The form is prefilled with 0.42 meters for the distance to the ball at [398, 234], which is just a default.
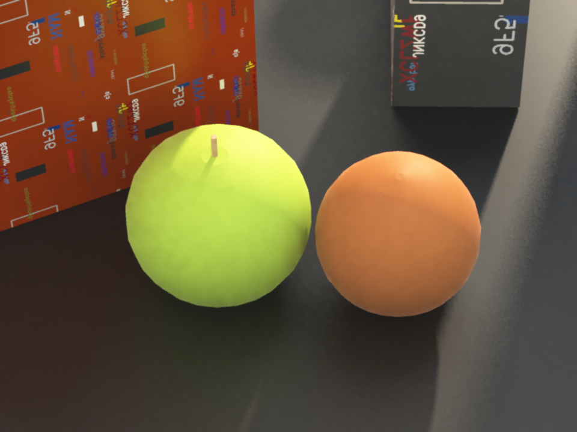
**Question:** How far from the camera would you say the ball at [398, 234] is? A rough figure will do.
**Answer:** approx. 0.75 meters

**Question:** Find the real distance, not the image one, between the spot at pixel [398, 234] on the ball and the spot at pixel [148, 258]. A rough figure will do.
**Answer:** approx. 0.1 meters

